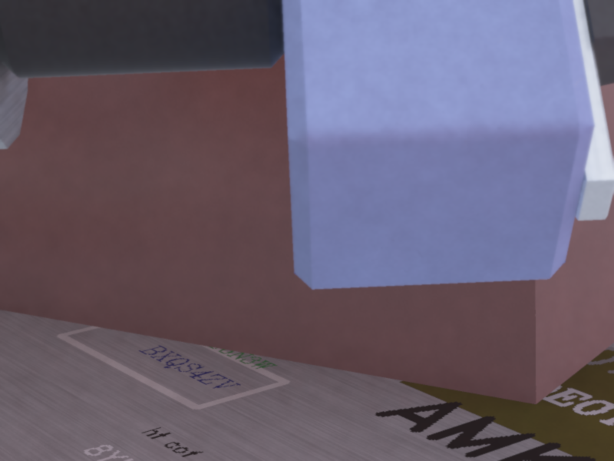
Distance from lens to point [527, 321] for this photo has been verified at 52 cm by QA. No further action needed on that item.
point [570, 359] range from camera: 55 cm.
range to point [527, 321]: 52 cm.
